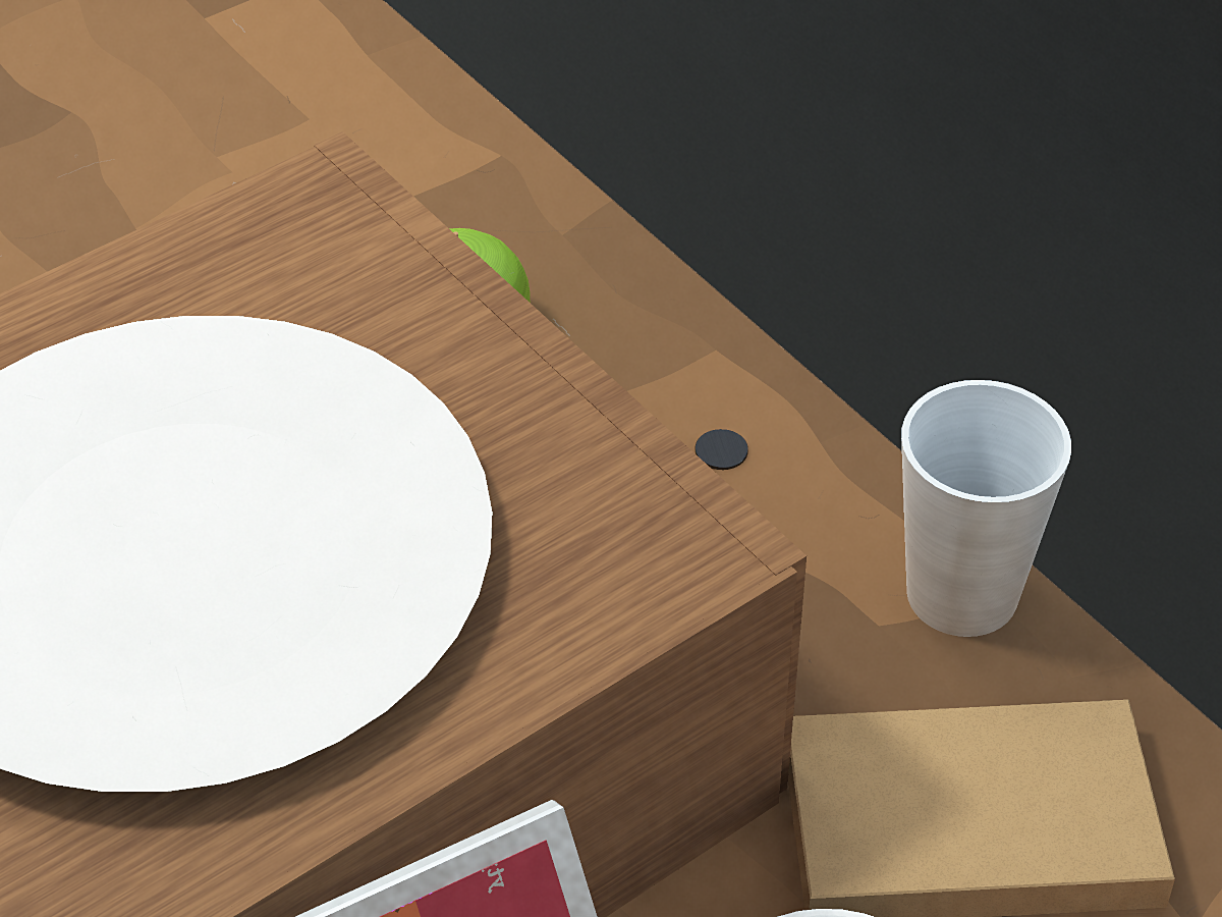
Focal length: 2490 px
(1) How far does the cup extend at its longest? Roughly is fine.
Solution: 11 cm end to end.
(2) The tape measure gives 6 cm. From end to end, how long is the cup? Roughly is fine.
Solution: 6 cm end to end.
